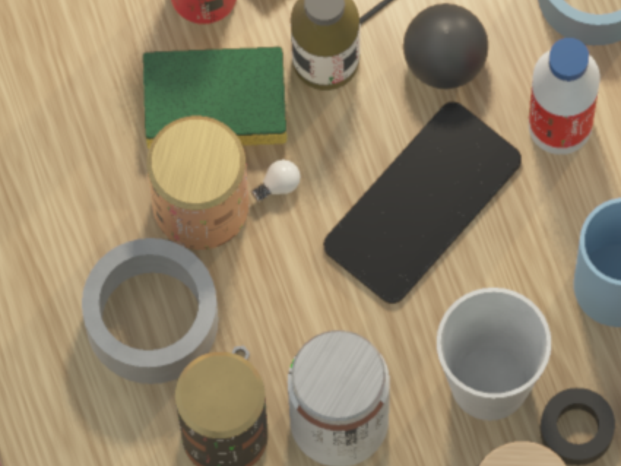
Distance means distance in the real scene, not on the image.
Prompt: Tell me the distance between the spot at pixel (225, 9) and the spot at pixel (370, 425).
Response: 0.4 m

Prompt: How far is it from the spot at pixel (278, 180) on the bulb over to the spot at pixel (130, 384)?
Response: 0.2 m

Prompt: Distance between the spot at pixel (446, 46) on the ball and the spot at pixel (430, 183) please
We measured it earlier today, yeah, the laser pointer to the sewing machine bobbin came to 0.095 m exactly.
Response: 0.1 m

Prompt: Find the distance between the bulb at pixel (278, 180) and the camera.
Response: 3.4 m

